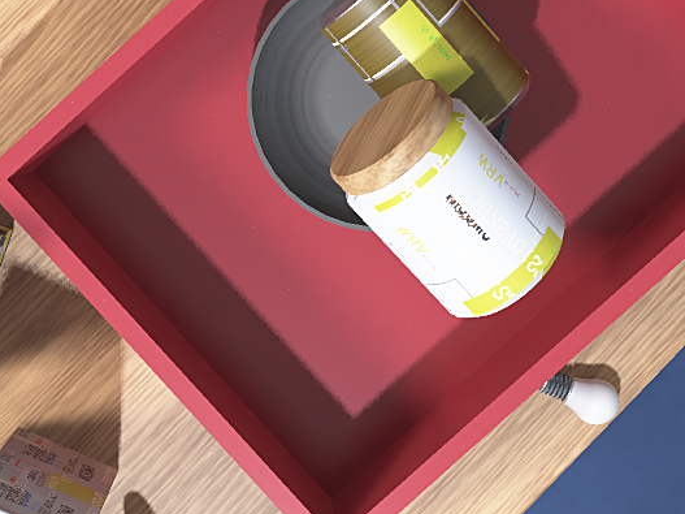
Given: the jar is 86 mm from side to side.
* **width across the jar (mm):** 86
